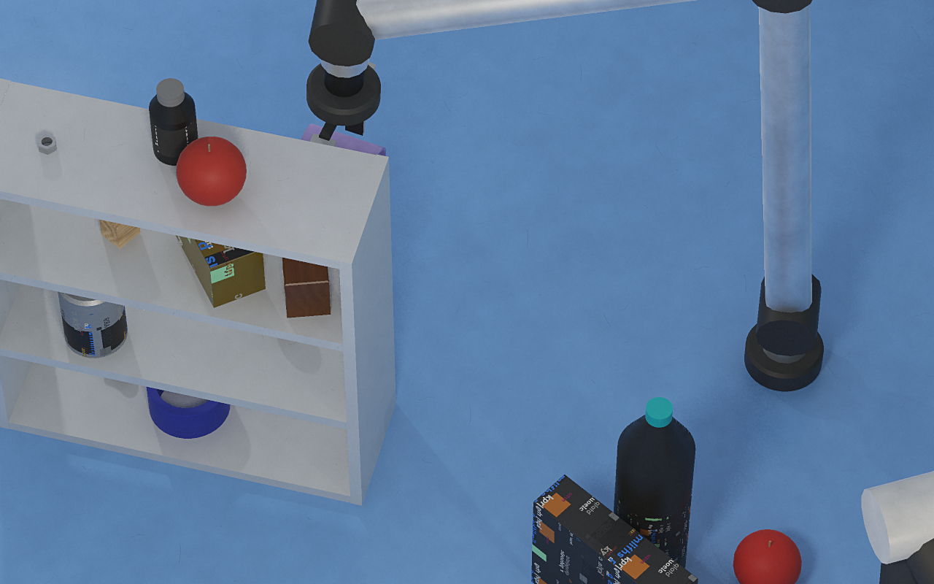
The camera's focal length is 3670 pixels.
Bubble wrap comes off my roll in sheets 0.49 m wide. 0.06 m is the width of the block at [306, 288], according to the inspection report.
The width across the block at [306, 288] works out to 0.06 m.
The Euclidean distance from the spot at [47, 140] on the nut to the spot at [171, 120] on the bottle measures 0.2 m.
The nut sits 5.03 m from the camera.
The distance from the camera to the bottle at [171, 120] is 4.94 m.
